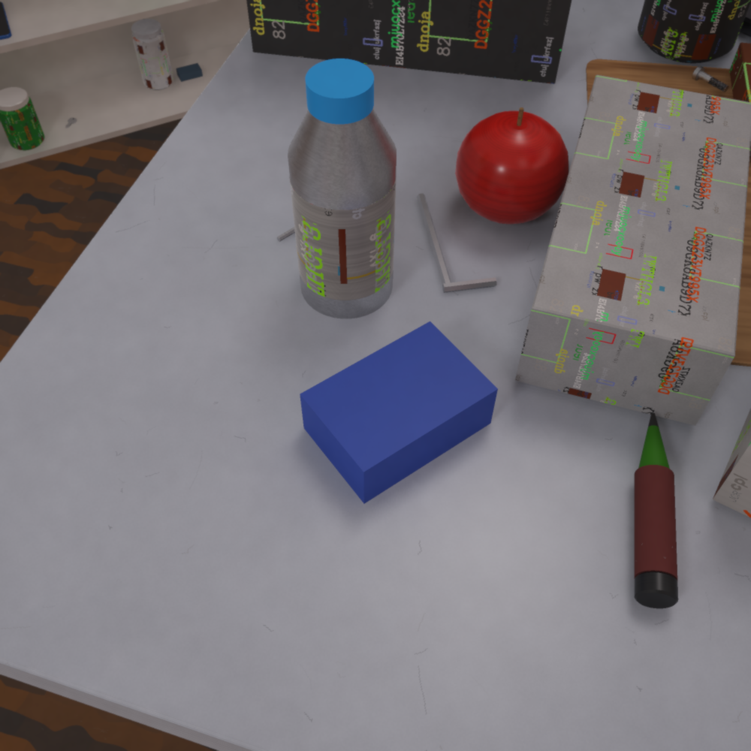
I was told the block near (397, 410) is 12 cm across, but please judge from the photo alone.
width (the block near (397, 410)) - 6 cm.
